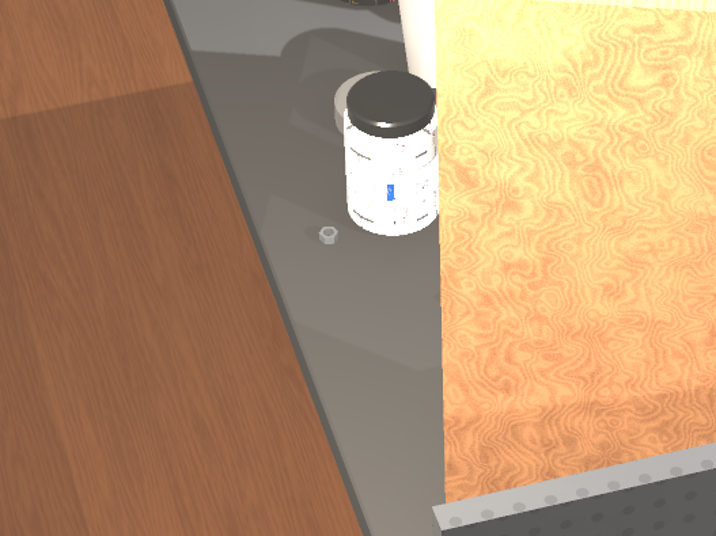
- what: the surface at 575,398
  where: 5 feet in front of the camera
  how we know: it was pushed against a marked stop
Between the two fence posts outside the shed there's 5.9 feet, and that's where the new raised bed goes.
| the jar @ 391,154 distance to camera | 6 feet |
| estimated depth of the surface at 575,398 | 5 feet |
